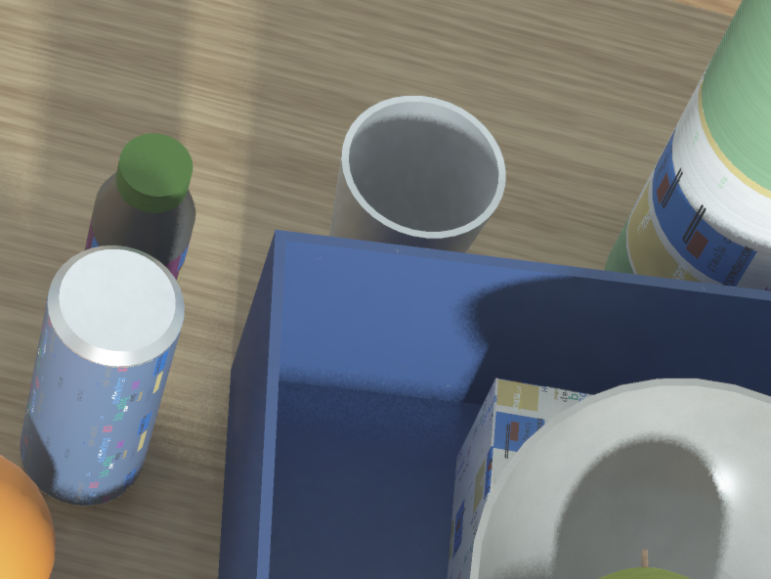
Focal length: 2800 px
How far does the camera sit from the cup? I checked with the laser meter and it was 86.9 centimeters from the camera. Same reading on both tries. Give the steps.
Depth = 86.9 cm (from the question)
So the depth is 86.9 cm.
